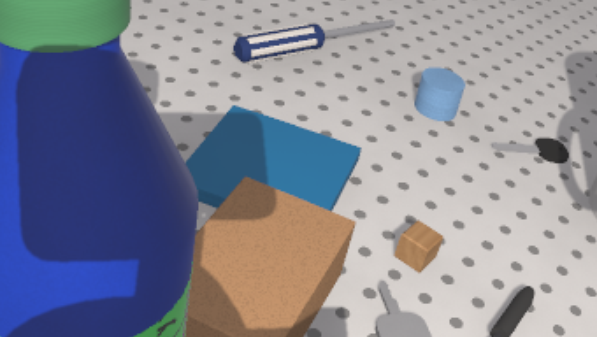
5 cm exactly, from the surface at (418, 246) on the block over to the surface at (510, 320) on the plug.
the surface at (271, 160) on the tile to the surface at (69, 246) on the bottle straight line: 23 cm
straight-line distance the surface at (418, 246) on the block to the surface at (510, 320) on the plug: 5 cm
